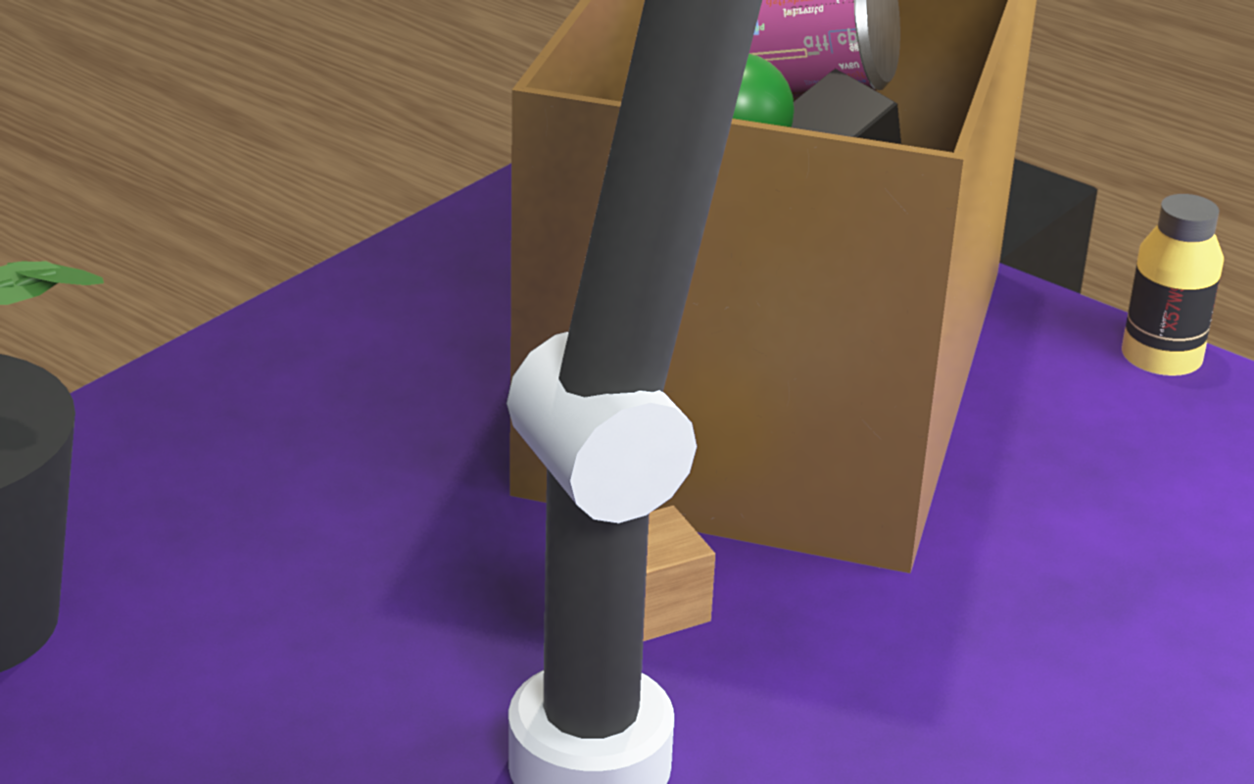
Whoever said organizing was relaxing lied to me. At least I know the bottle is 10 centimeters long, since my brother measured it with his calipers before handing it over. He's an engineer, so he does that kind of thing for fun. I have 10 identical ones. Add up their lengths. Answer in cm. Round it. 100 centimeters
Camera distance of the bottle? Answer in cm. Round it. 122 centimeters
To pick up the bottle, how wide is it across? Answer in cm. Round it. 4 centimeters
